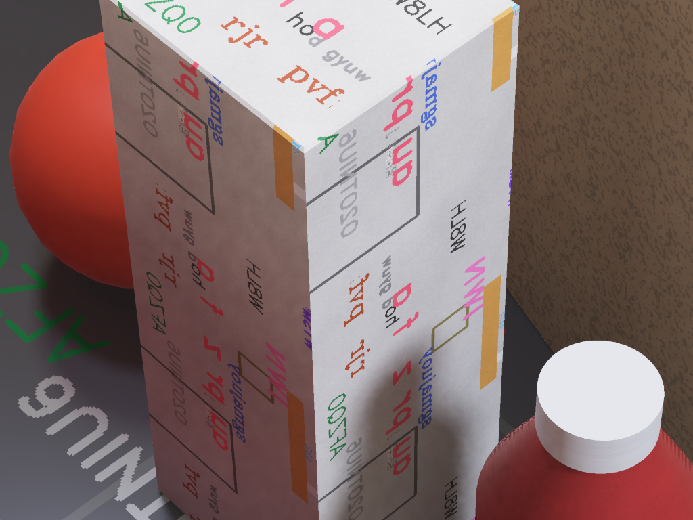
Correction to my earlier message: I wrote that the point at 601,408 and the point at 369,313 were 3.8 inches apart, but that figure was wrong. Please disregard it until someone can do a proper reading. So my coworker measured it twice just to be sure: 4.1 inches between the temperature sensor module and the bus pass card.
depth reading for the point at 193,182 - 25.3 inches
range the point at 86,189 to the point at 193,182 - 5.6 inches
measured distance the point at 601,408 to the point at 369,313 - 2.8 inches
